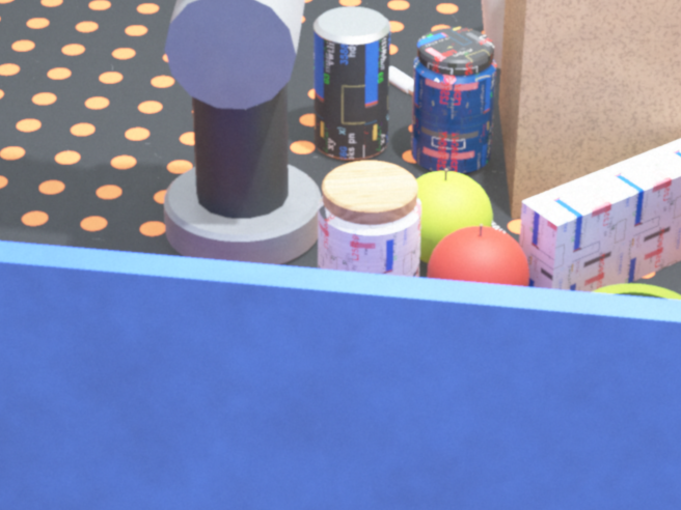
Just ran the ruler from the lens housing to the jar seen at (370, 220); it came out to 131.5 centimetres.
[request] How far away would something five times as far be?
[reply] Going by the figure you gave, it's 657.5 centimetres.
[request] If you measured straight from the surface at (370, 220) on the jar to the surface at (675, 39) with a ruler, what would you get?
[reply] Straight line: 29.5 centimetres.
